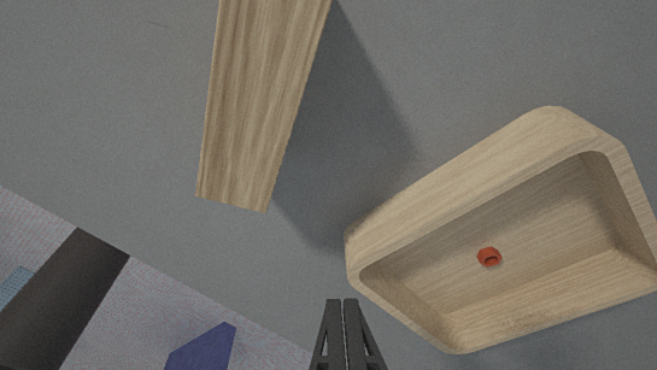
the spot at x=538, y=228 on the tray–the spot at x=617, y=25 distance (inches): 4.8
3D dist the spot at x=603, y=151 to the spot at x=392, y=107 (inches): 3.7
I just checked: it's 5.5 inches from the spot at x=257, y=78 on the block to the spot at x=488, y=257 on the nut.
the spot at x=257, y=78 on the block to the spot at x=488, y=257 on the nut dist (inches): 5.5
